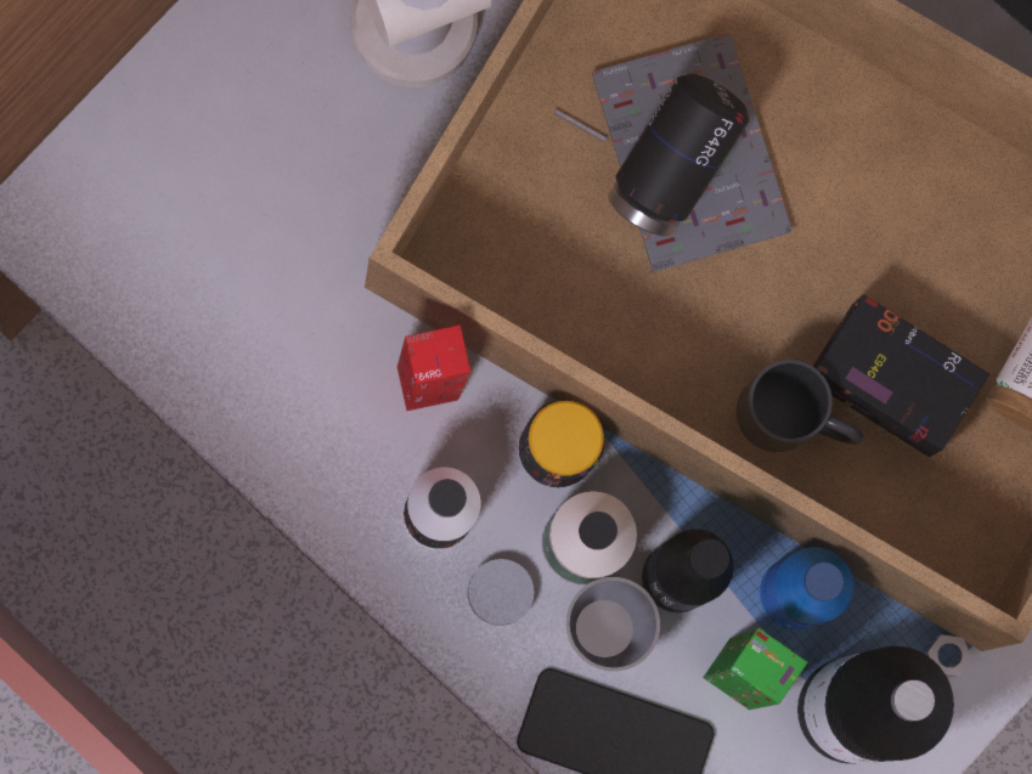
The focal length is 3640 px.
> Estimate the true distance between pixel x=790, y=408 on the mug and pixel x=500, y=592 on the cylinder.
Approx. 0.29 m
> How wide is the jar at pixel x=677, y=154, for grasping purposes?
Approx. 0.07 m
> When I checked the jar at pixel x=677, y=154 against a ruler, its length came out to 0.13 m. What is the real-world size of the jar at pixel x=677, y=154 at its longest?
0.13 m
